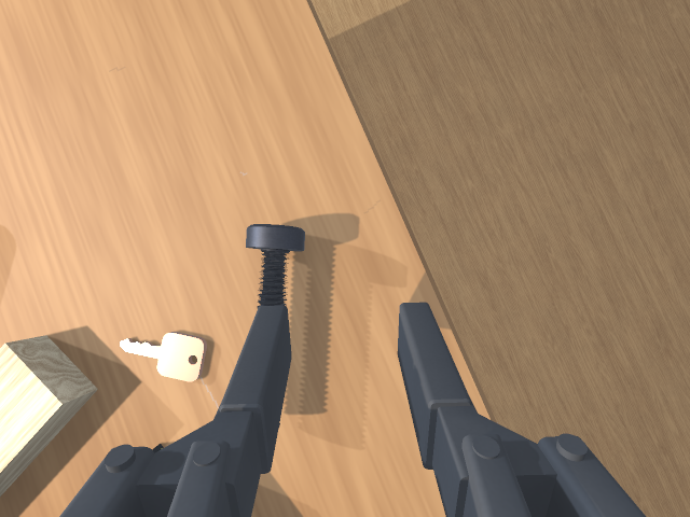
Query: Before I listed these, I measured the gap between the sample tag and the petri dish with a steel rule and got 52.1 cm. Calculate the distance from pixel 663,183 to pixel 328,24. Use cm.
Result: ~89.4 cm.
